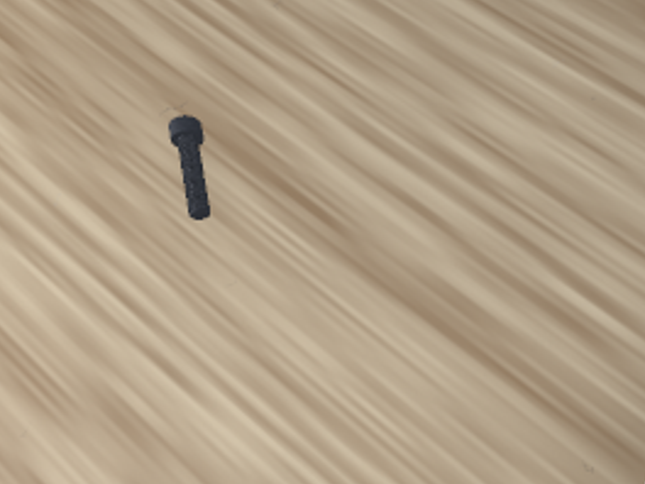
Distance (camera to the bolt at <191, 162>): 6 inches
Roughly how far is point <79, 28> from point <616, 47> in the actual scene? approximately 6 inches
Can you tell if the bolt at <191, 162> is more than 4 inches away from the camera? yep
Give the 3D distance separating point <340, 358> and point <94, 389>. approximately 2 inches
